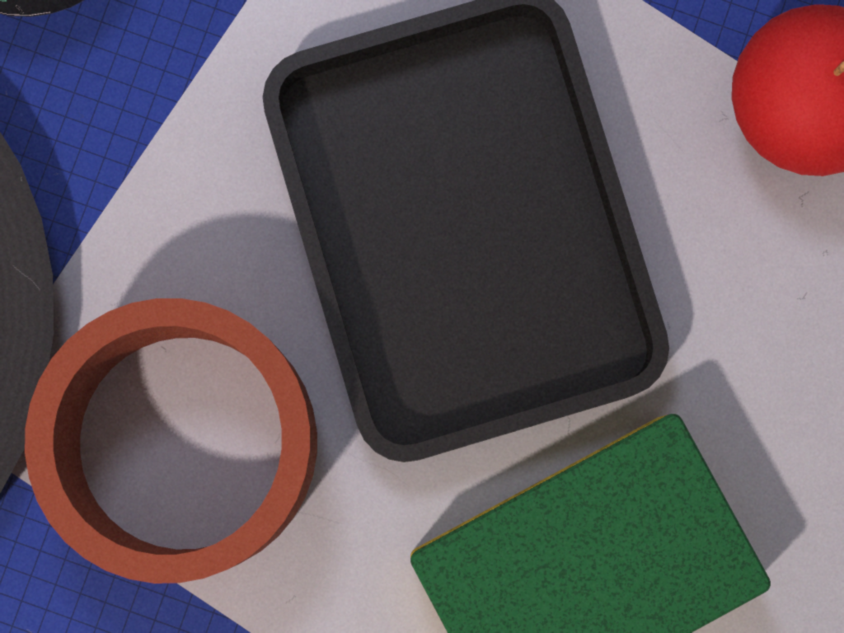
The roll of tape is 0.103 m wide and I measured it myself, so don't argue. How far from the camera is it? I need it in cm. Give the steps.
Actual span ≈ 10.3 cm (given)
Edge pixels: (44, 512), (293, 368)
Apparent span = √((293 - 44)² + (512 - 368)²) = 288 px
Focal length ≈ 1740 px
Depth = focal length × actual span / apparent span = 1740 × 10.3 / 288 = 62.2 cm
